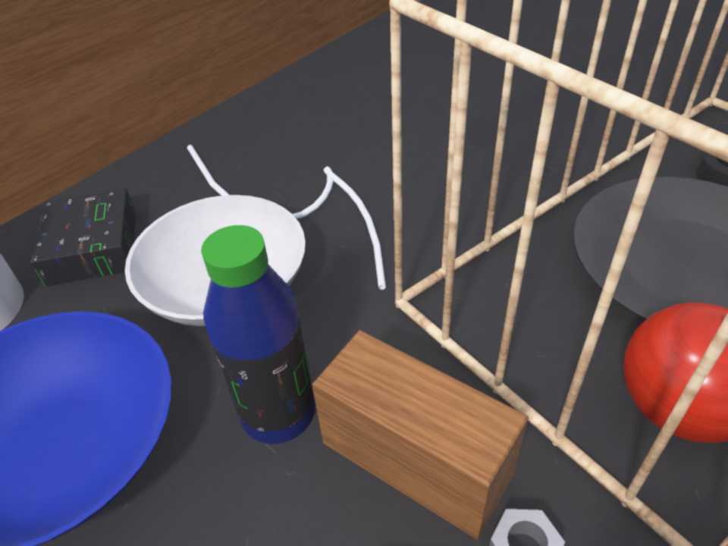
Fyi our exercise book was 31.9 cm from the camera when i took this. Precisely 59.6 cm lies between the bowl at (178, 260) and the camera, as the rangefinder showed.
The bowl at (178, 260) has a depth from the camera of 59.6 cm.
